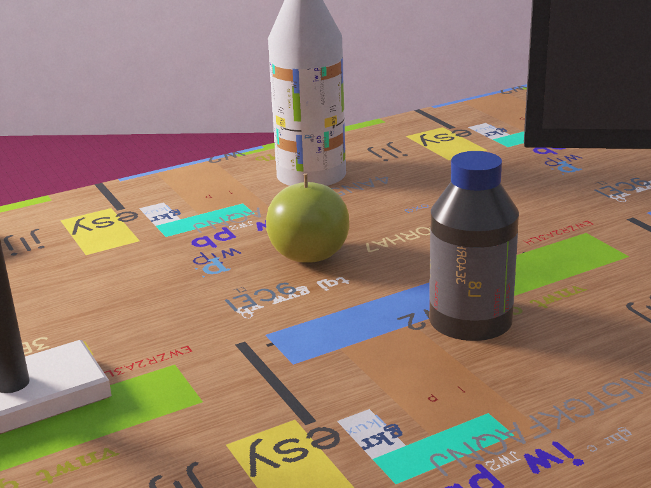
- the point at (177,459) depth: 53 cm
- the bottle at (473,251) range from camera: 59 cm
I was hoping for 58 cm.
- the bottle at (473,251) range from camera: 59 cm
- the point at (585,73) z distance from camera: 53 cm
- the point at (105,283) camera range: 70 cm
